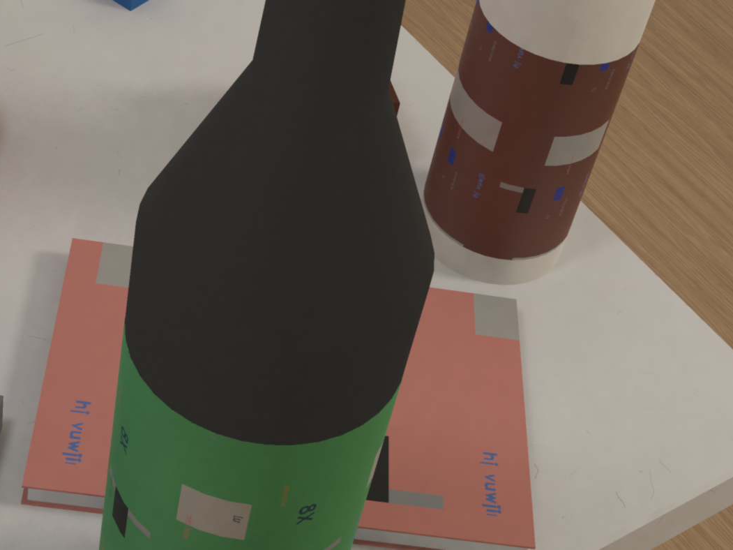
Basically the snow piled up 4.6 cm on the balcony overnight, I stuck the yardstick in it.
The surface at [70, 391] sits 58.2 cm from the camera.
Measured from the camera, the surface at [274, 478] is 41.3 cm away.
